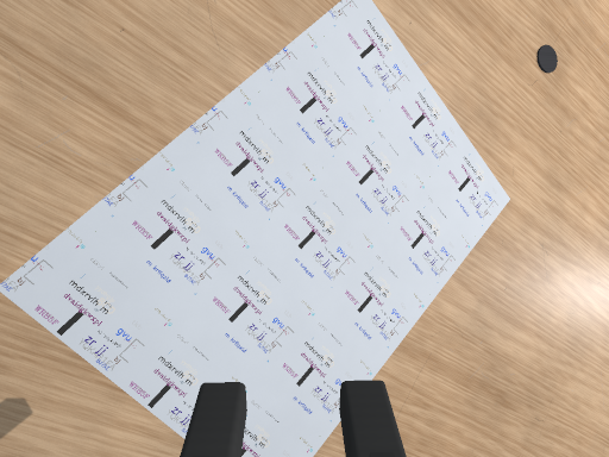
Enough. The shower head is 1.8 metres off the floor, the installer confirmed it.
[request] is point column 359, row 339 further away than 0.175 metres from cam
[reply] yes
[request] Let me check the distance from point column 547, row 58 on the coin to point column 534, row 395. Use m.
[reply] 0.301
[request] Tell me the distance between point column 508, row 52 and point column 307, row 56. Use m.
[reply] 0.191
